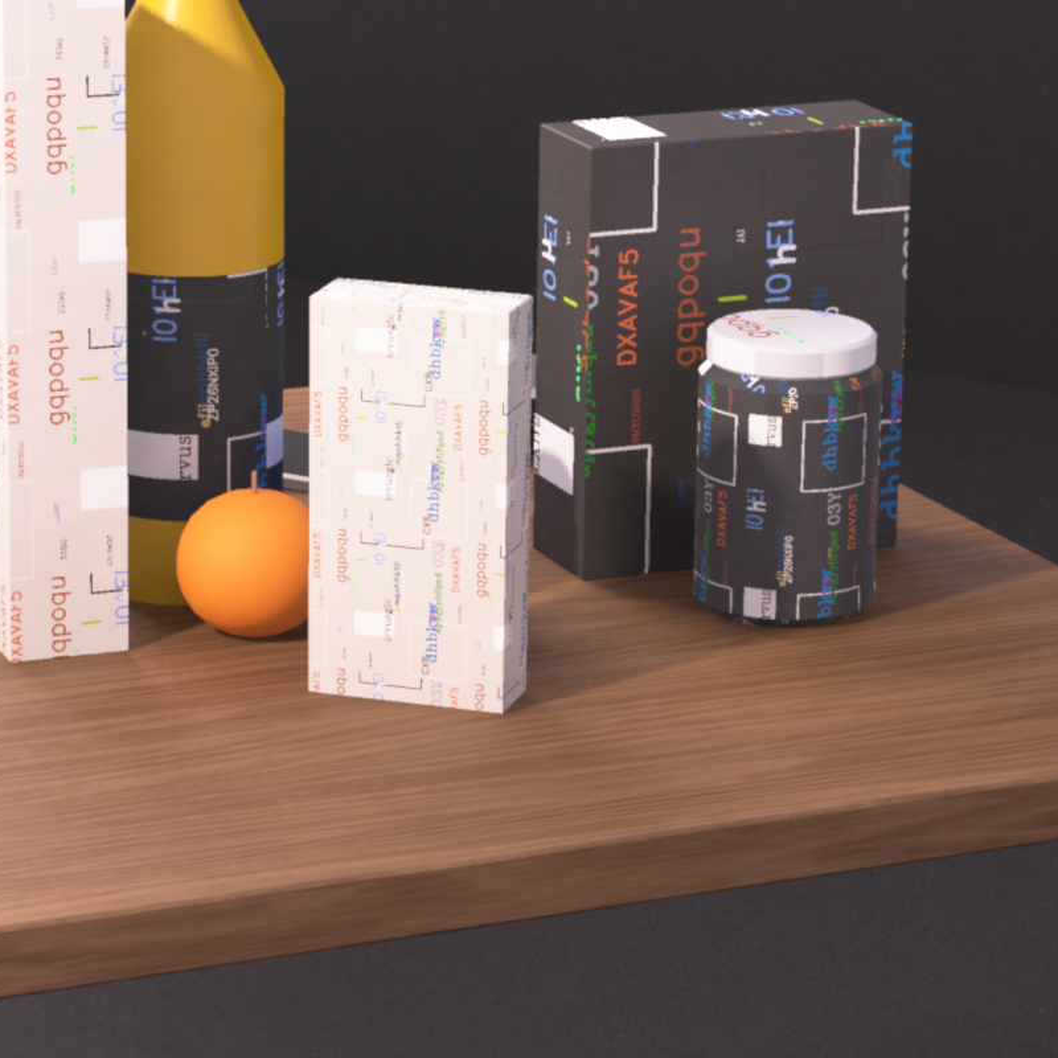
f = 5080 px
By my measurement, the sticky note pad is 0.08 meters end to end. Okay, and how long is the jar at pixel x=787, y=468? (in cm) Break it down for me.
Distance from the camera ≈ 231.4 cm
Edges: (783, 627), (792, 310)
Size in pixels = √((792 − 783)² + (627 − 310)²) = 317 px
Physical size = distance from the camera × size in pixels ÷ focal length = 231.4 × 317 ÷ 5080 = 14.4 cm
